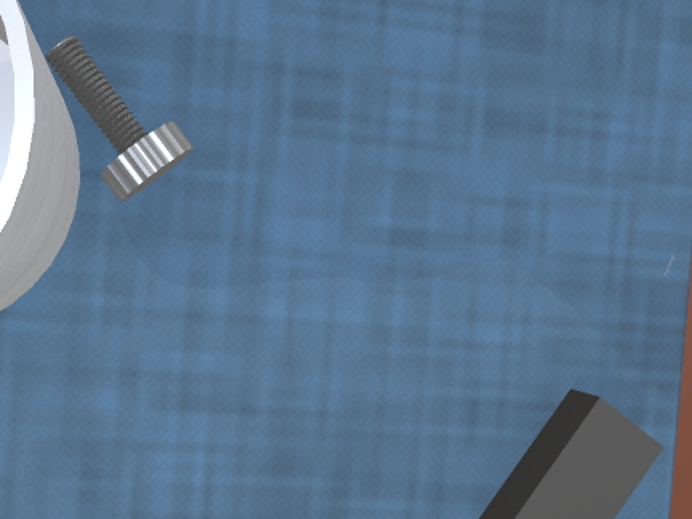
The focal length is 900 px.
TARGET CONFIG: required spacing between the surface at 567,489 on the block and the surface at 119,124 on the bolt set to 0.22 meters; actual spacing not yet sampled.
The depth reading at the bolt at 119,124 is 0.23 meters.
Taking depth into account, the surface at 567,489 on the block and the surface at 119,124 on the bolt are 0.16 meters apart.
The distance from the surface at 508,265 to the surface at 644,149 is 0.06 meters.
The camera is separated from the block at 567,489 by 0.25 meters.
